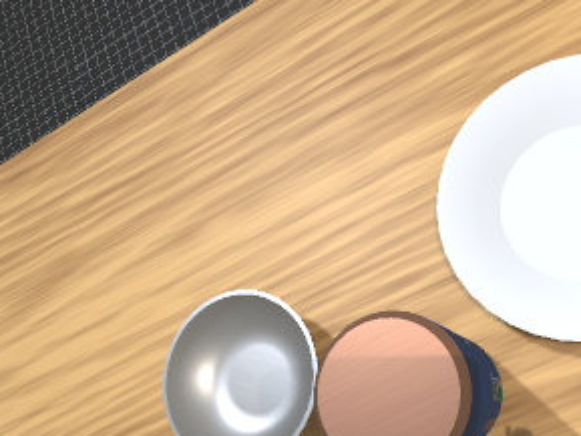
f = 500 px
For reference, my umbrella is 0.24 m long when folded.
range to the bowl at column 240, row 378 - 0.369 m
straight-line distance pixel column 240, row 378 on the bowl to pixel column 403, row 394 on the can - 0.191 m
